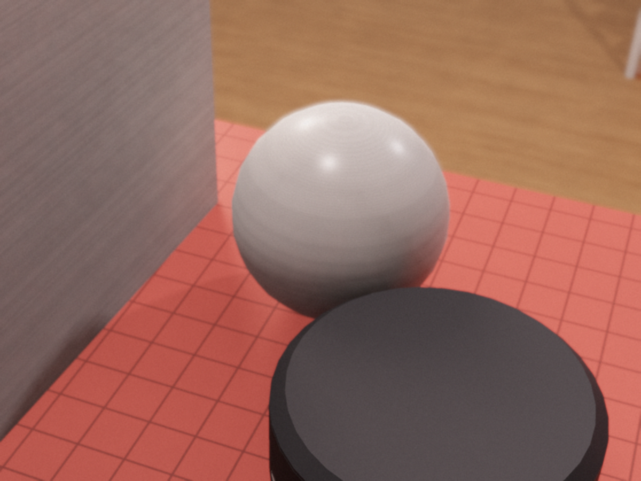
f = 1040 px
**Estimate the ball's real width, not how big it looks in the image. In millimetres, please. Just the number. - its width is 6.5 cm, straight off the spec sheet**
65

